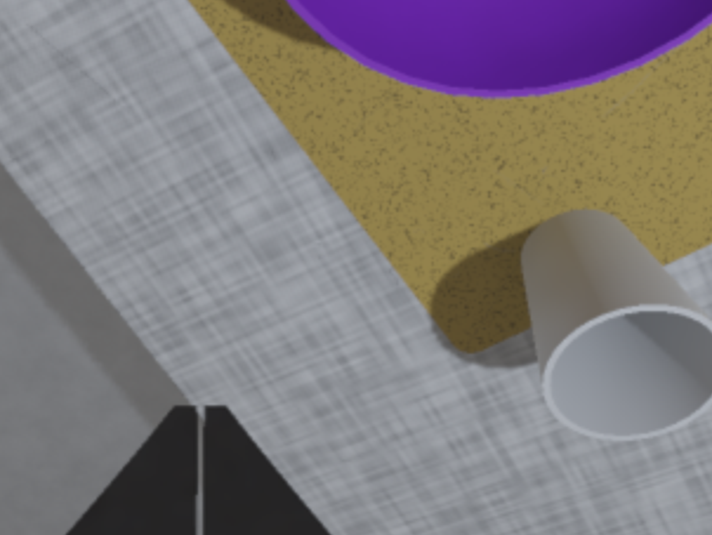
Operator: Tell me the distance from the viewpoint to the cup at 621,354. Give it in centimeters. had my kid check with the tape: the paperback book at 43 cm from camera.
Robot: 48.2 cm
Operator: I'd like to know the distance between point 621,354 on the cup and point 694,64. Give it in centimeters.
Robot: 13.8 cm
